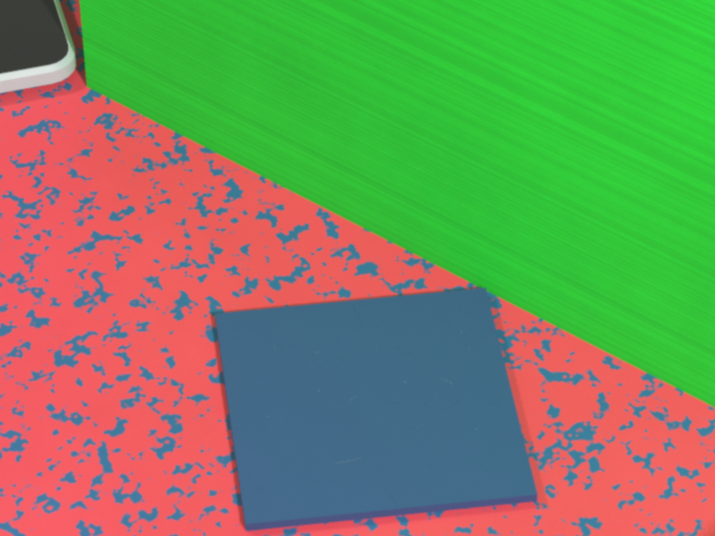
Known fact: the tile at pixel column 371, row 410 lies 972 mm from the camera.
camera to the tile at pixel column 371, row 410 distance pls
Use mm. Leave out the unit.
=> 972
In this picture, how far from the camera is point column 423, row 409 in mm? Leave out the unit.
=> 973
